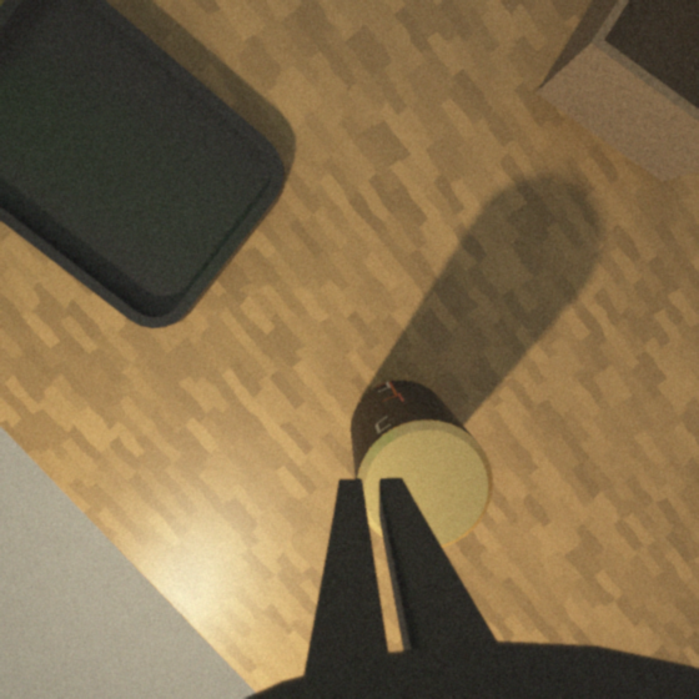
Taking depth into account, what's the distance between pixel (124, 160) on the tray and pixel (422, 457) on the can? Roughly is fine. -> Around 28cm
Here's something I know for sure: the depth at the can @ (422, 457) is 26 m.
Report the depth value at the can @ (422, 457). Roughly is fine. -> That 26 m doesn't fit this picture. I'd estimate 26cm.
